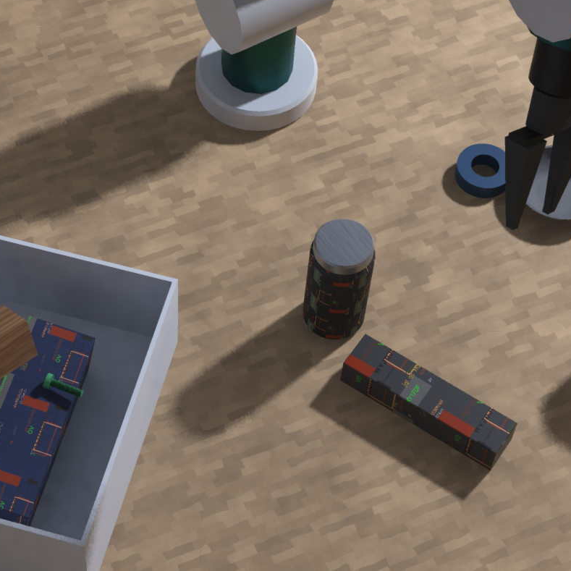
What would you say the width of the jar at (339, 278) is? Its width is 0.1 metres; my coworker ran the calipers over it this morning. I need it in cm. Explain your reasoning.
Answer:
Real size = 10.0 cm (given)
There's nothing to calculate: the width is 10.0 cm.
